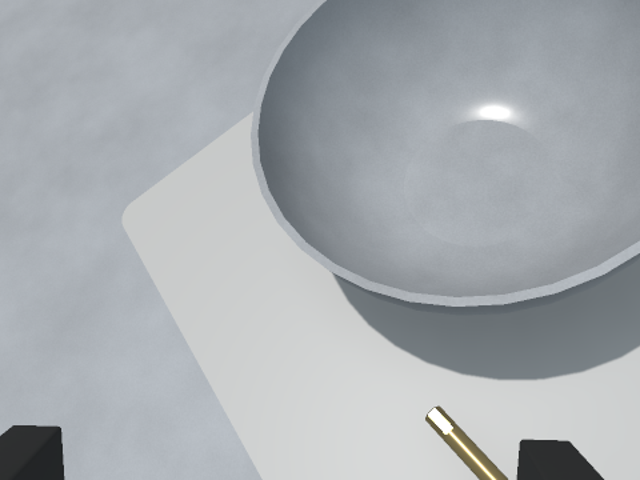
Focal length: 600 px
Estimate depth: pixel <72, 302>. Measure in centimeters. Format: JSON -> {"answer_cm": 30.8}
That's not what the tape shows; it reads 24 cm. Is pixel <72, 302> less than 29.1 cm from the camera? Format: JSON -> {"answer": true}
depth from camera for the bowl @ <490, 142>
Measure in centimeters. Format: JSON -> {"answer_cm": 21.2}
